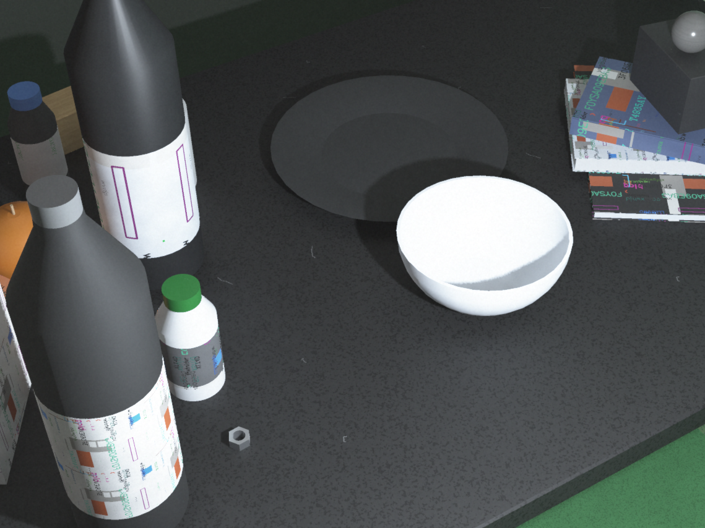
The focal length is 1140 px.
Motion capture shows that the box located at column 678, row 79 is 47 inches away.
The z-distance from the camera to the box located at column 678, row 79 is 47 inches.
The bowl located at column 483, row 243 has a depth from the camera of 45.8 inches.
